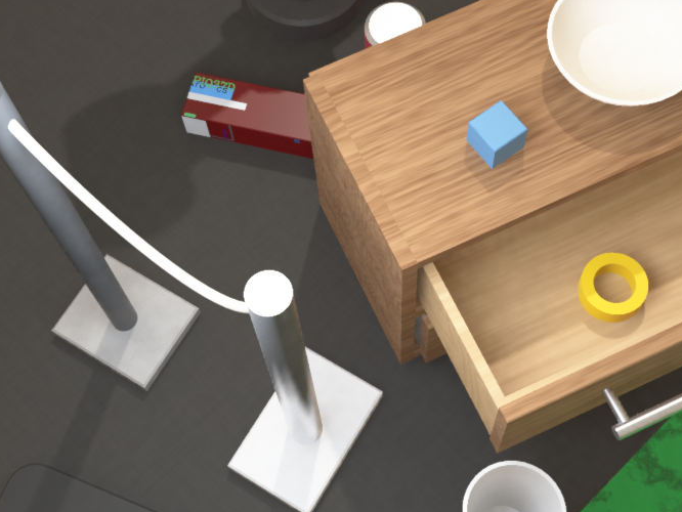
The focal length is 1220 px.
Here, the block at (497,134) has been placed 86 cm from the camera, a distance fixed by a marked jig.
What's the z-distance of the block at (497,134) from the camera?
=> 86 cm.
